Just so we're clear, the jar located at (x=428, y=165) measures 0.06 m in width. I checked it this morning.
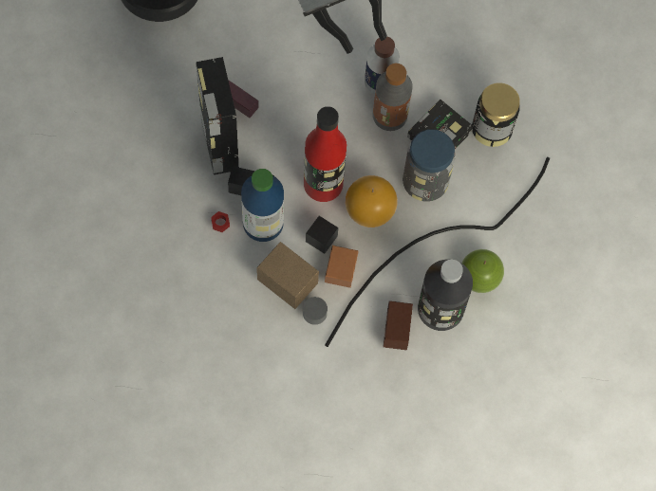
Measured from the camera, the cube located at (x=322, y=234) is 2.15 m away.
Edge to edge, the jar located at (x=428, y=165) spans 0.06 m.
